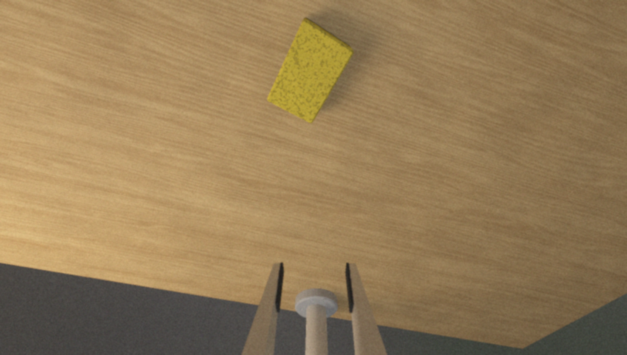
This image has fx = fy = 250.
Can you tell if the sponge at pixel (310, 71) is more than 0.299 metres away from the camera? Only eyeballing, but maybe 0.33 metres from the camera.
no

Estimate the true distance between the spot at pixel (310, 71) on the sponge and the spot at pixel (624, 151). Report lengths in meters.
0.427

